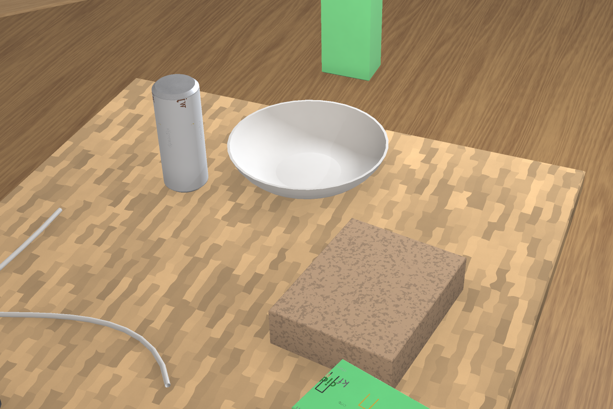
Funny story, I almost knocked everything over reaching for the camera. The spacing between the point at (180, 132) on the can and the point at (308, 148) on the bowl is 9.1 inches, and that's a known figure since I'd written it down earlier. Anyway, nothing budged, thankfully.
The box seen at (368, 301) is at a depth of 45.5 inches.
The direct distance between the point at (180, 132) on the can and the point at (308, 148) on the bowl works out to 9.1 inches.
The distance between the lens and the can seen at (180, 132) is 53.6 inches.
